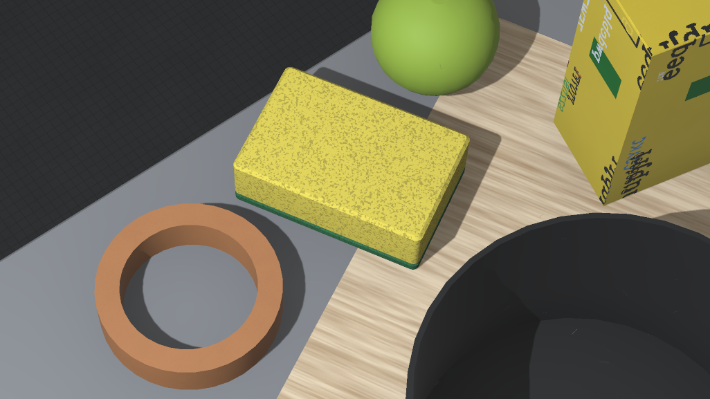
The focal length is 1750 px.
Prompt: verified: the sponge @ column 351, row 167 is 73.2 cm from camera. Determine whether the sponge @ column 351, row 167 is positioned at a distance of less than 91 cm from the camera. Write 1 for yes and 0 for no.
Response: 1

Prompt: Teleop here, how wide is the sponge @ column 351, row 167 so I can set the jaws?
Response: 6.1 cm

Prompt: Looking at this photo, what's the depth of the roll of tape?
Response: The camera is 73.9 cm from the roll of tape.

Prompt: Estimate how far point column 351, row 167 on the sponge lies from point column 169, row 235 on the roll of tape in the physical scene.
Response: I get 8.2 cm.

